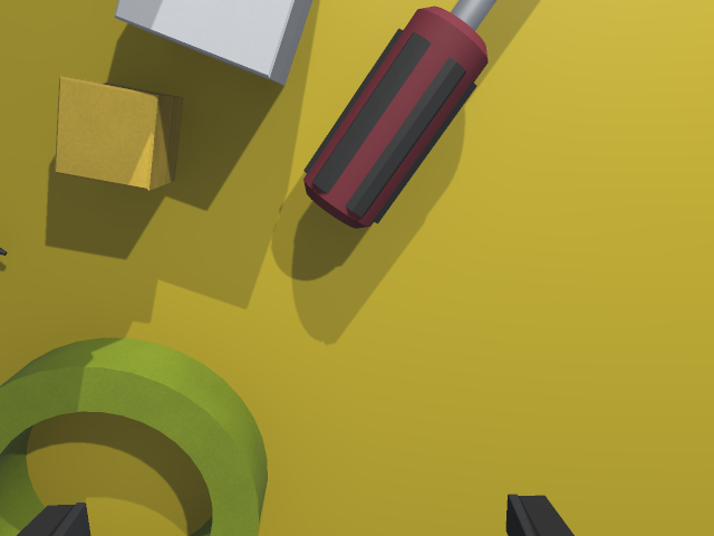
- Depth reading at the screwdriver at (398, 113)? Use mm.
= 156
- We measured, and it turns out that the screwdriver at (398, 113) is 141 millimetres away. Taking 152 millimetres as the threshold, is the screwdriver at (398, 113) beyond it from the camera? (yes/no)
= no
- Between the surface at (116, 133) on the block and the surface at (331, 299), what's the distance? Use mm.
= 79
